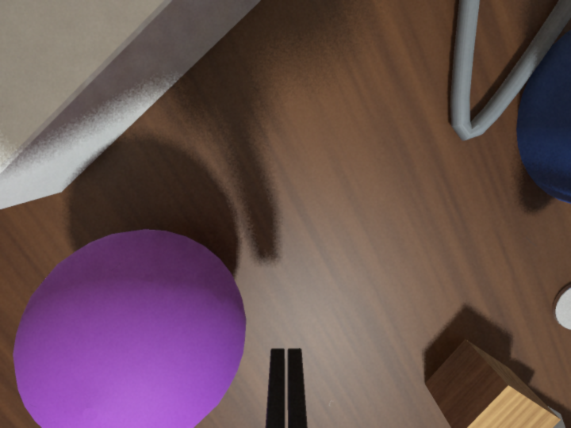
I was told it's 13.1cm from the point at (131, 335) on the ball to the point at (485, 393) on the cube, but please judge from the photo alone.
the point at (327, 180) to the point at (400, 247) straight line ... 4.3cm.
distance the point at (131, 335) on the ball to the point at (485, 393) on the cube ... 13.3cm.
